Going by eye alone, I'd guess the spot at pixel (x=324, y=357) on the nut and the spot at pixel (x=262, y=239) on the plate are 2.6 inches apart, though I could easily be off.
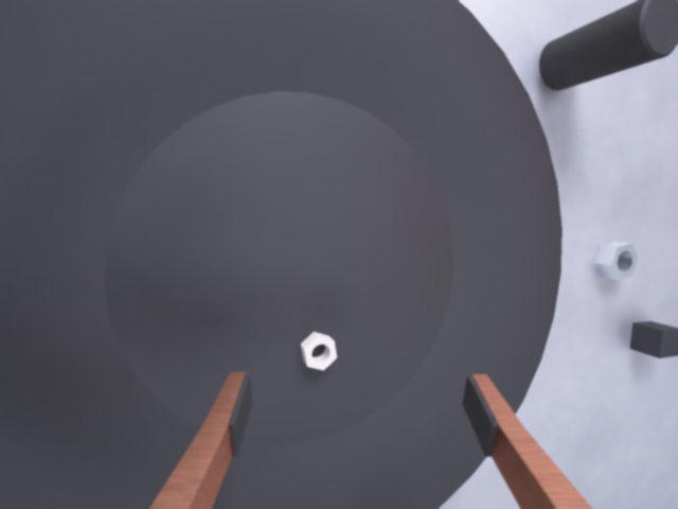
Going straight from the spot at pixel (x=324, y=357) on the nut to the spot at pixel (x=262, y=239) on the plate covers 2.2 inches.
